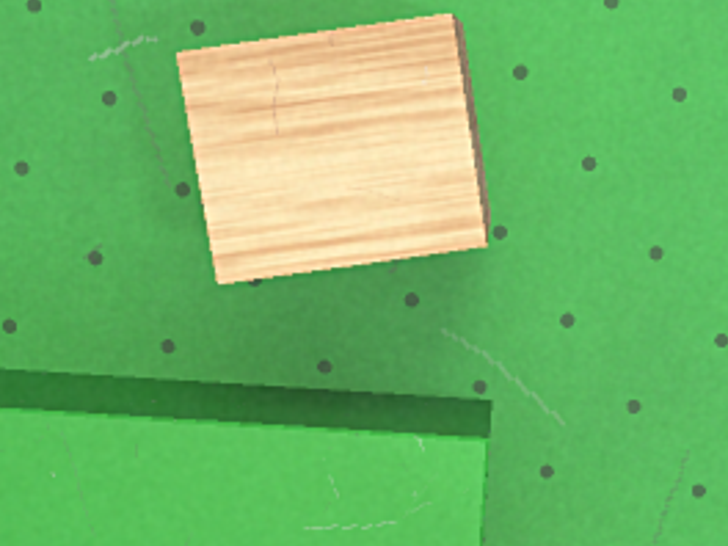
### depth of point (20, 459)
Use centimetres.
21.1 centimeters

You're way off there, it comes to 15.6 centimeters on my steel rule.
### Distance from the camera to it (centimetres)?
15.6 centimeters

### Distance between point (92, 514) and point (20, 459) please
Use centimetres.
0.8 centimeters

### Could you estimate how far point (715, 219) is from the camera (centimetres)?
16.7 centimeters

